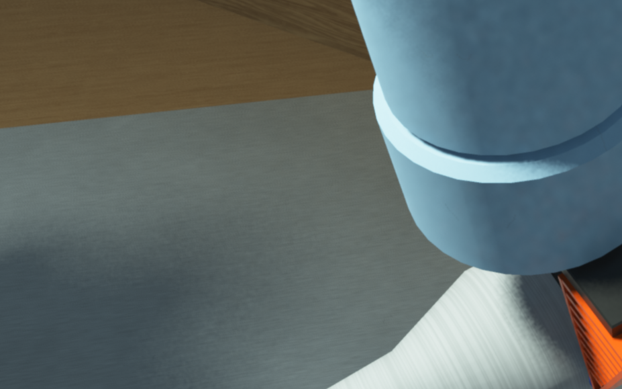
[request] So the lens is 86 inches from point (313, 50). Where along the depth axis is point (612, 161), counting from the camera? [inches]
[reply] 7 inches from the camera.
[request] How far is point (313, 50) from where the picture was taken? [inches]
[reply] It's 86 inches away.
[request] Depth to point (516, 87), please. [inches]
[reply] 6 inches from the camera.
